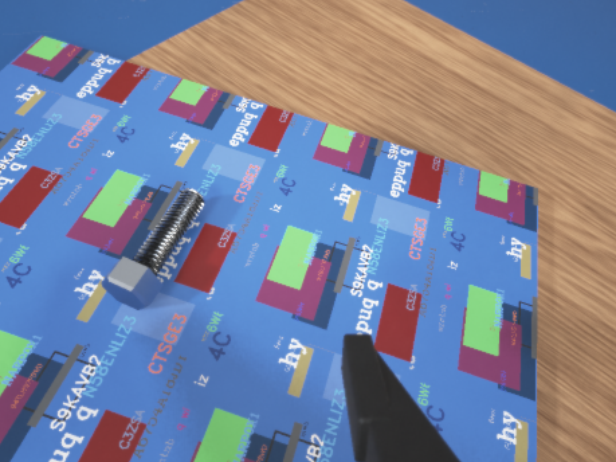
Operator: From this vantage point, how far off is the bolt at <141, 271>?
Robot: Approx. 5.8in.
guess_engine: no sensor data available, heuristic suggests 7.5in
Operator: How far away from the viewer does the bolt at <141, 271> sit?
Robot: Approx. 5.8in.
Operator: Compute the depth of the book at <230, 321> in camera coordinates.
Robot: Approx. 6.2in.
